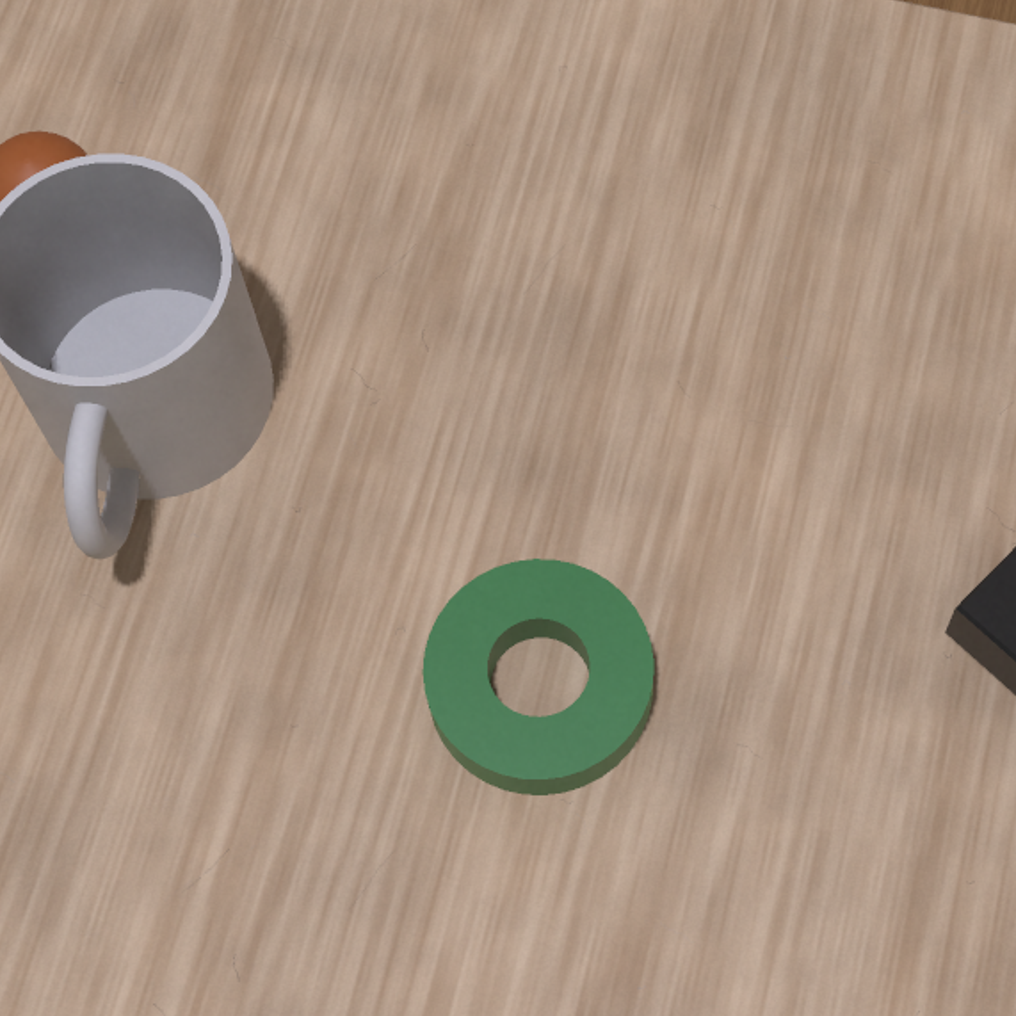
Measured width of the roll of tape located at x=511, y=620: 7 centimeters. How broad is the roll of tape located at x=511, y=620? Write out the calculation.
Actual size = 7.0 cm (as stated)
No estimate is needed, so the answer is 7.0 cm.
